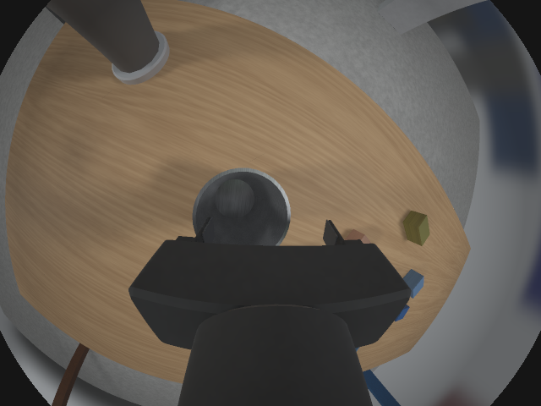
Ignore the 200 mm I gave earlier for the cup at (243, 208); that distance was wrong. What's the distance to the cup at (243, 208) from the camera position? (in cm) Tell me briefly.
25 centimetres from the camera.

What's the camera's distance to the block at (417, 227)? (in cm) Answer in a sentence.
It's 31.4 centimetres away.

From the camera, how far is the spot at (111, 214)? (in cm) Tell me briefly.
Around 20.3 centimetres.

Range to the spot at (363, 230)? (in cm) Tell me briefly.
32.2 centimetres.

